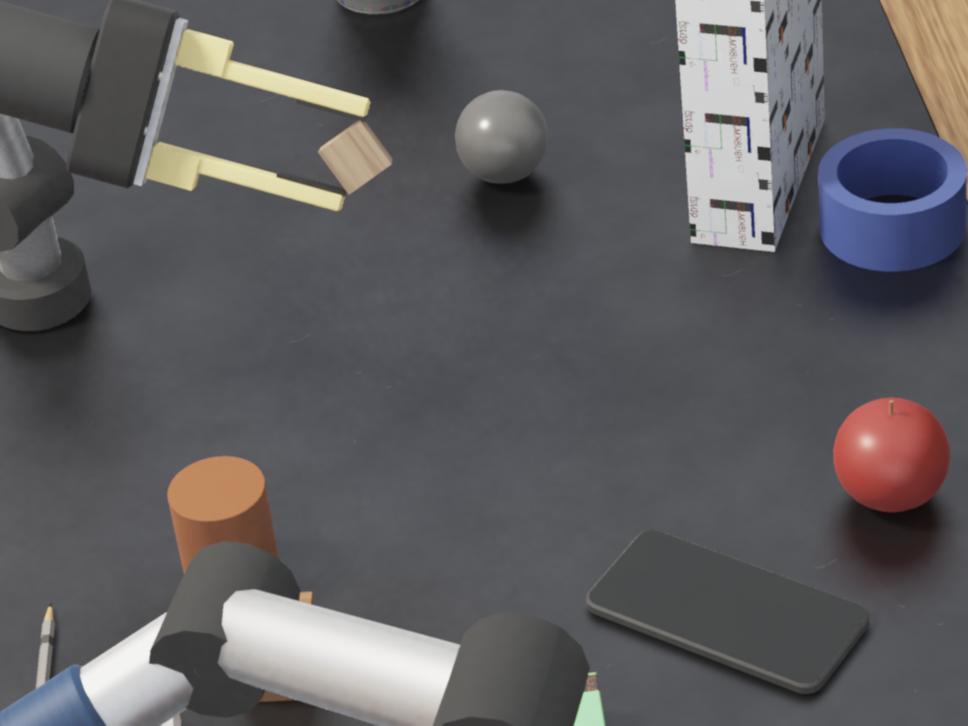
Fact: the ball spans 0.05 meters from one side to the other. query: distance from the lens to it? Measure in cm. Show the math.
Physical span = 5.0 cm (as stated)
Endpoints: (455, 137), (547, 137)
Span in the image = 547 - 455 = 92 px
Focal length: about 3010 px
Depth = focal length * physical span / span in the image = 3010 * 5.0 / 92 = 163.6 cm
